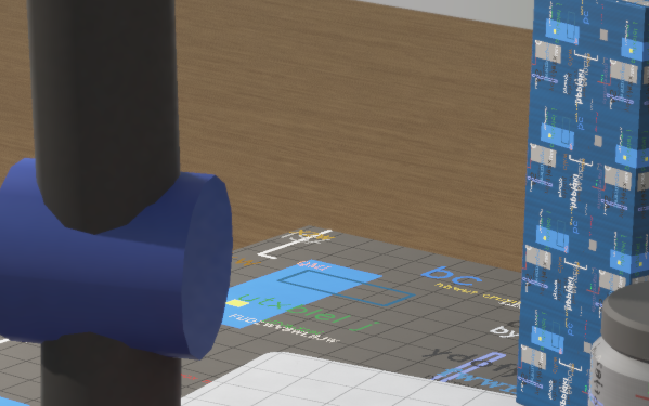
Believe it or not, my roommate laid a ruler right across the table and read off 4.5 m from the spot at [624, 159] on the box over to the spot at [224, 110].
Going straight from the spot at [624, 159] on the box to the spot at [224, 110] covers 4.5 m.
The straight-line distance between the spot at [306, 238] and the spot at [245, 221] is 3.35 m.
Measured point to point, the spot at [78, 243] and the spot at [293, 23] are 5.5 m apart.
